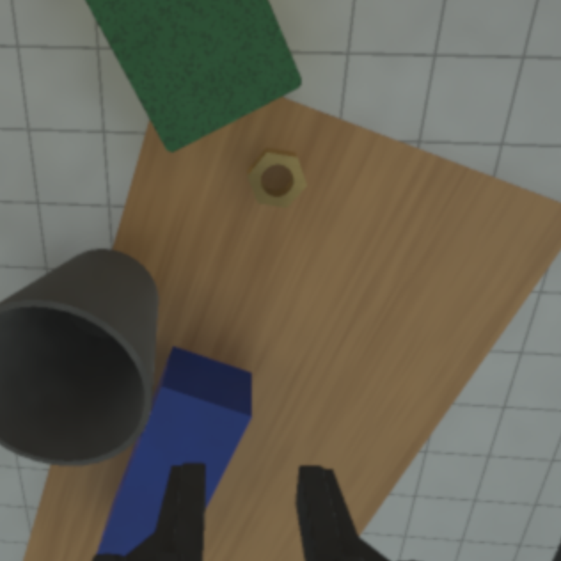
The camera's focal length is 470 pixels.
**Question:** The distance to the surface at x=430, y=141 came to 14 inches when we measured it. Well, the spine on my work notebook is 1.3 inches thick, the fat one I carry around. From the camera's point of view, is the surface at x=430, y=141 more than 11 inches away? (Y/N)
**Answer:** Y

